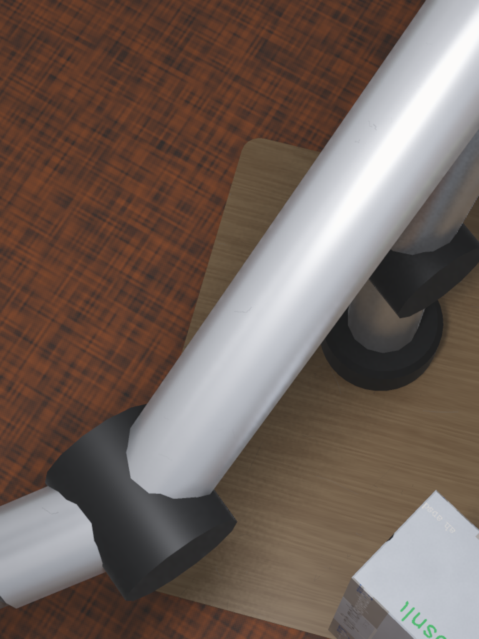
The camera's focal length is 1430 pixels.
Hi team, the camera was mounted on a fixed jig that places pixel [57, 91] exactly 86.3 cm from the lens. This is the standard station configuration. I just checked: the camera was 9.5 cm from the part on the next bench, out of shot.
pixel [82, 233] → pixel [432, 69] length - 41 cm
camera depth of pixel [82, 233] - 83.2 cm
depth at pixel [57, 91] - 86.3 cm
